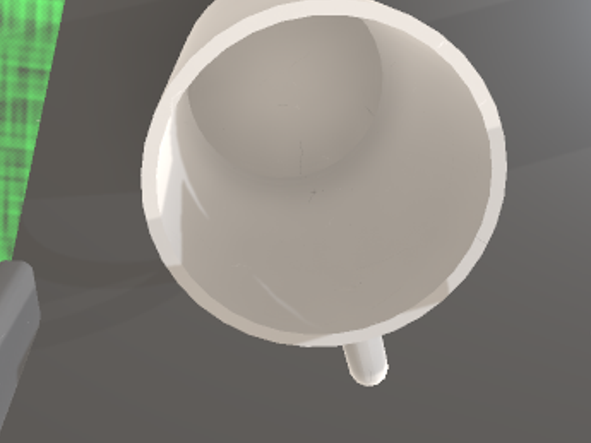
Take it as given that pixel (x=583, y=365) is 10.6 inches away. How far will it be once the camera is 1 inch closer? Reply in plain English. That comes to 9.6 inches.
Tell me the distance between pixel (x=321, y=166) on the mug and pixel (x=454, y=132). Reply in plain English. Straight line: 3.3 inches.
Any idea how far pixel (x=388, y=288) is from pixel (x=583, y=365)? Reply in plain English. Straight line: 5.9 inches.
